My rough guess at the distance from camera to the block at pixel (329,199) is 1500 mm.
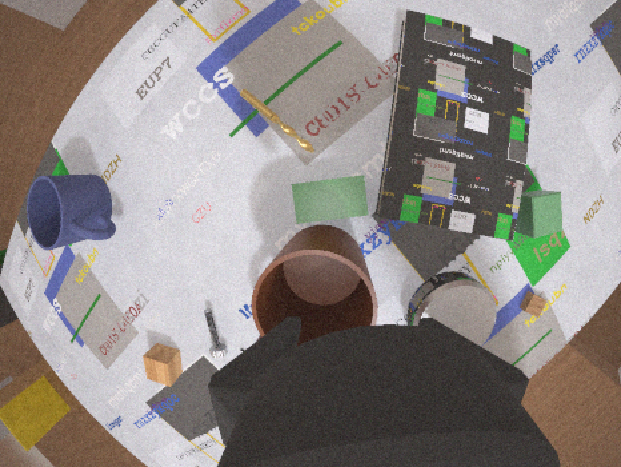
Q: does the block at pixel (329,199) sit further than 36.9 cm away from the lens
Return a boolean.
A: false
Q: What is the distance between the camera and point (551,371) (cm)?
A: 110.1
